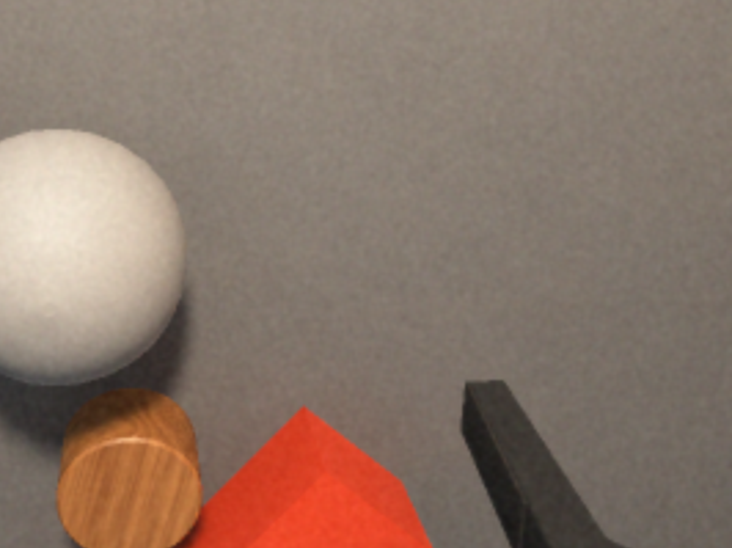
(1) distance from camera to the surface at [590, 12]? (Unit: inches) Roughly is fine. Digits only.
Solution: 12
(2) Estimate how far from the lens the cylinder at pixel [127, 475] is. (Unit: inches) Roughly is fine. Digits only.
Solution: 12
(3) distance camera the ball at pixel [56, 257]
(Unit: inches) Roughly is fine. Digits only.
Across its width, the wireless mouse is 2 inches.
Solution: 9
